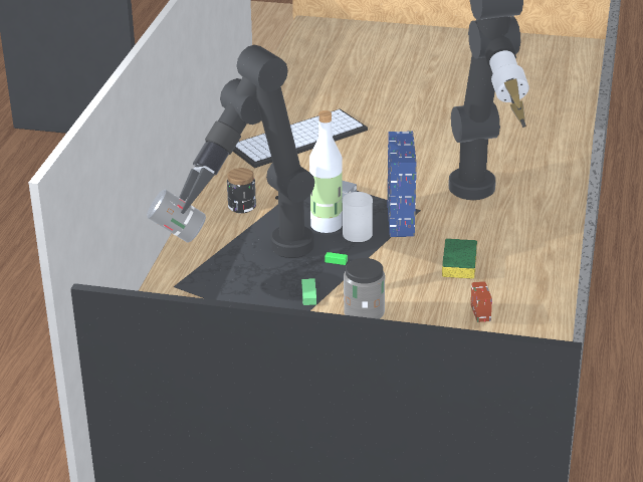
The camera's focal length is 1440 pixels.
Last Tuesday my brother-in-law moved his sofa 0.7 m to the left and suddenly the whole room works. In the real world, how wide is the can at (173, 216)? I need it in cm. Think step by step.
Distance ≈ 312.3 cm
Endpoints: (167, 229), (184, 202)
Apparent size = √((184 − 167)² + (229 − 202)²) = 32 px
Actual size = distance × apparent size / focal length = 312.3 × 32 / 1440 = 6.9 cm
